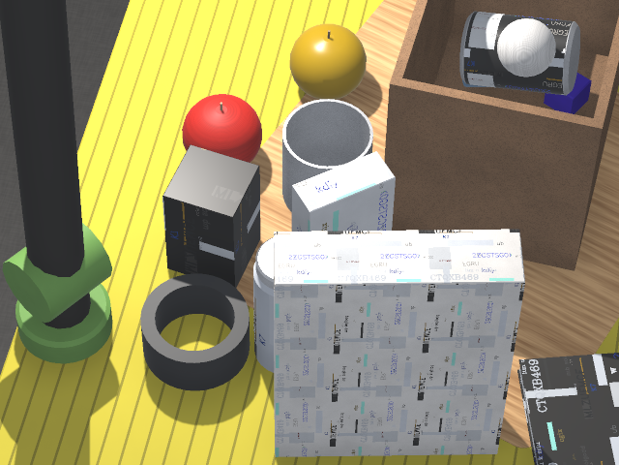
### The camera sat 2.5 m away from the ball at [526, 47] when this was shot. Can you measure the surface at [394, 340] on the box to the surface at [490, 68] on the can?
0.5 m

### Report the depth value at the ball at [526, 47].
2.5 m

